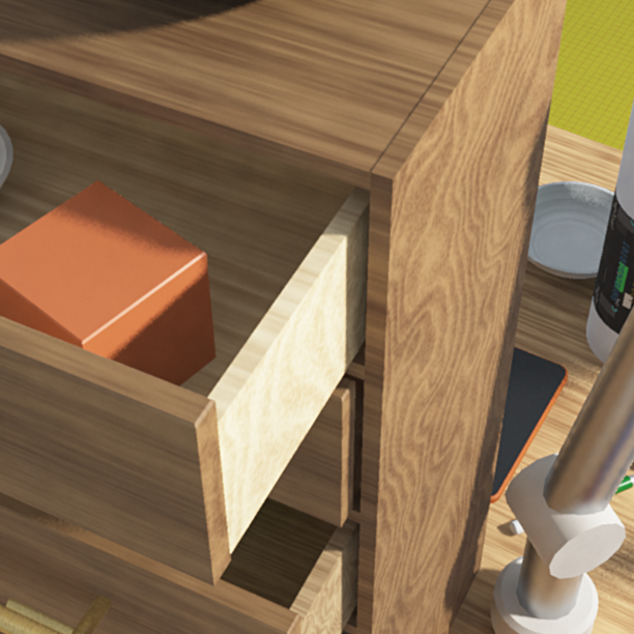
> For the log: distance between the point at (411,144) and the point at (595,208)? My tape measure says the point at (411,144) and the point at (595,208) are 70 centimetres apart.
70 centimetres
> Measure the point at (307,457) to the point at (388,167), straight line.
It comes to 15.4 centimetres.
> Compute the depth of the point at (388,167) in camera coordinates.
The camera is 44.4 centimetres from the point at (388,167).
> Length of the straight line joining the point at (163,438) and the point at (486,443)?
I get 40 centimetres.
